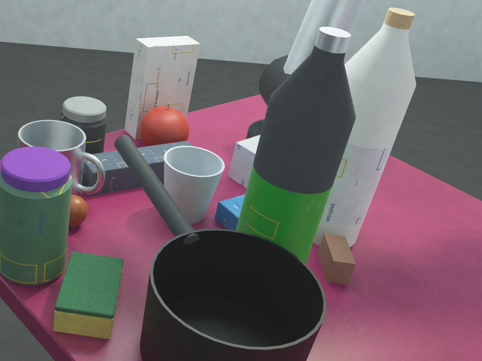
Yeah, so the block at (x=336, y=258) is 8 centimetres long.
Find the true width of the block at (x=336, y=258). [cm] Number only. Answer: 5
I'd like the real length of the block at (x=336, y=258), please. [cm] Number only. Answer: 8
